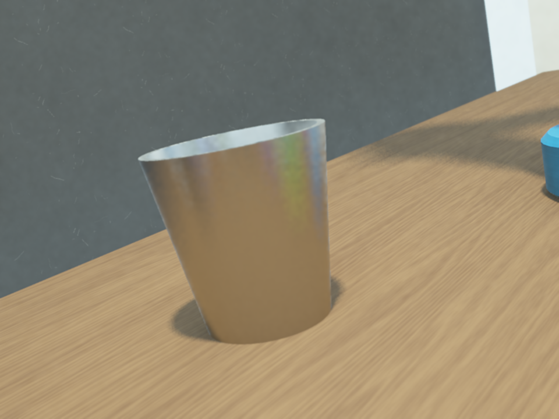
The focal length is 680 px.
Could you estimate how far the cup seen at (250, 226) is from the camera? 240 millimetres
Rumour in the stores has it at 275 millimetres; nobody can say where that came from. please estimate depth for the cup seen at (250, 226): 240 millimetres
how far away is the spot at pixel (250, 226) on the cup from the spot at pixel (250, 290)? 25 millimetres
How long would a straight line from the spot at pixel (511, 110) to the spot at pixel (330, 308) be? 575 millimetres
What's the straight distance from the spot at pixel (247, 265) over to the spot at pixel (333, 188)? 291 millimetres
